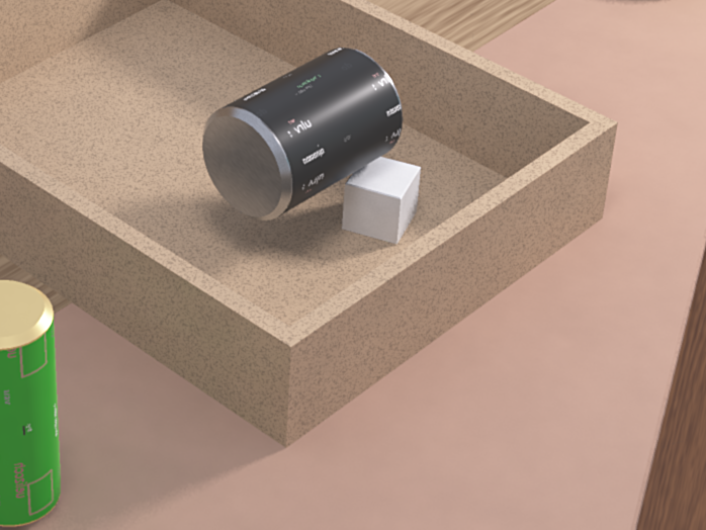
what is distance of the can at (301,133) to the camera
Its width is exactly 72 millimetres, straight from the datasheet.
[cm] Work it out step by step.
Real span ≈ 7.2 cm (as stated)
Edges: (274, 80), (331, 185)
Apparent span = √((331 - 274)² + (185 - 80)²) = 119 px
Focal length ≈ 2010 px
Distance from the camera = focal length × real span / apparent span = 2010 × 7.2 / 119 = 121.6 cm
